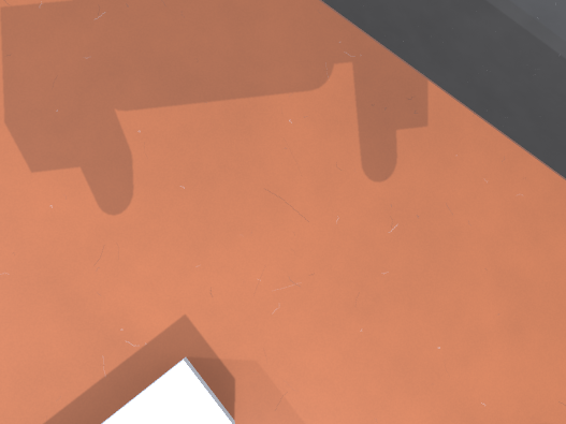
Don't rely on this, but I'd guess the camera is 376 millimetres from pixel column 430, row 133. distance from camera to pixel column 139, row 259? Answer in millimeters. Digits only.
251

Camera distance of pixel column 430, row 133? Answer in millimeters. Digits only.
276

